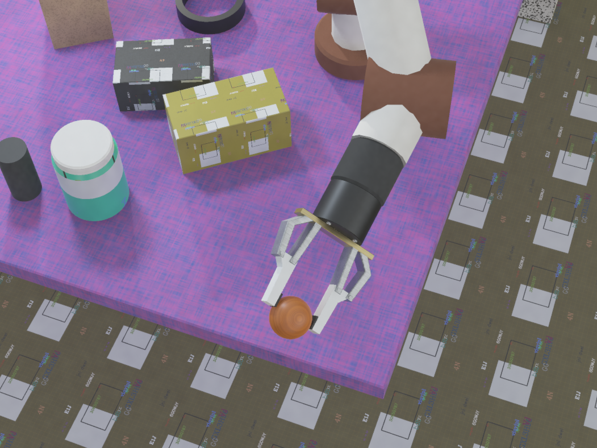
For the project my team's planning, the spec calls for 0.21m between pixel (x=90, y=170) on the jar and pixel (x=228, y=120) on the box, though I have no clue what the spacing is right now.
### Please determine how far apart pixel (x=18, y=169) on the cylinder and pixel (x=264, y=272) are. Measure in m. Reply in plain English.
As the crow flies, pixel (x=18, y=169) on the cylinder to pixel (x=264, y=272) is 0.312m.

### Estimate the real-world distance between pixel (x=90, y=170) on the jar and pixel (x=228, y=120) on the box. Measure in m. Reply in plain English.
The straight-line distance between pixel (x=90, y=170) on the jar and pixel (x=228, y=120) on the box is 0.179m.

